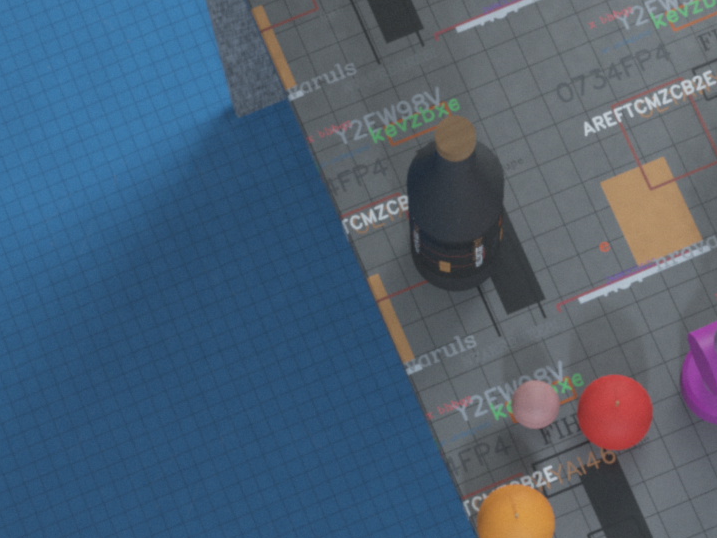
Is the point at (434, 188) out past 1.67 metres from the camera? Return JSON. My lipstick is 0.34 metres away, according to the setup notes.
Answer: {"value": true}
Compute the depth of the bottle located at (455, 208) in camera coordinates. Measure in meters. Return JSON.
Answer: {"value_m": 2.02}
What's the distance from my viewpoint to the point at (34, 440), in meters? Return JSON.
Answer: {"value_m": 2.94}
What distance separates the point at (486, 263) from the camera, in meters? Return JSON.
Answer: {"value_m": 2.17}
